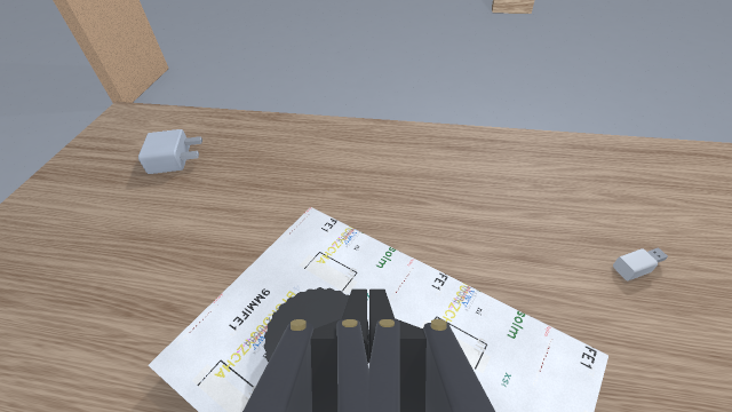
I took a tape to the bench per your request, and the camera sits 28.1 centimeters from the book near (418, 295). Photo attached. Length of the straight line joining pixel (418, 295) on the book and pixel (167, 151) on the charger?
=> 29.7 centimeters
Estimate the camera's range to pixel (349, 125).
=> 46.4 centimeters
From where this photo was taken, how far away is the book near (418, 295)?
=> 28.1 centimeters
